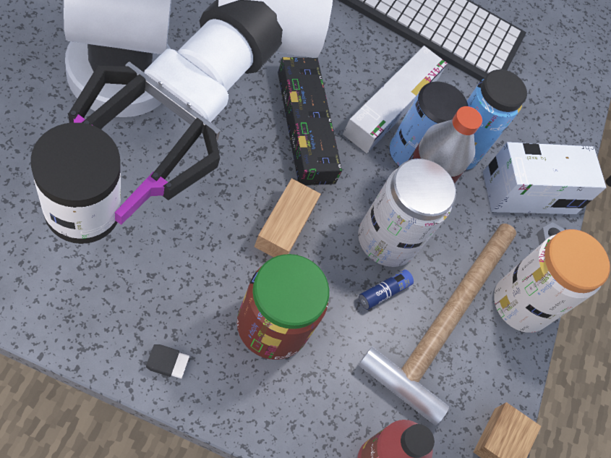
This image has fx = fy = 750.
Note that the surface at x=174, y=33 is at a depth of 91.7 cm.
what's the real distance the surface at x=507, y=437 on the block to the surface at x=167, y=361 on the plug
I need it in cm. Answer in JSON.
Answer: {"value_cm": 34.3}
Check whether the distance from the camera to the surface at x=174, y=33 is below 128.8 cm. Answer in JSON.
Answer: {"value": true}
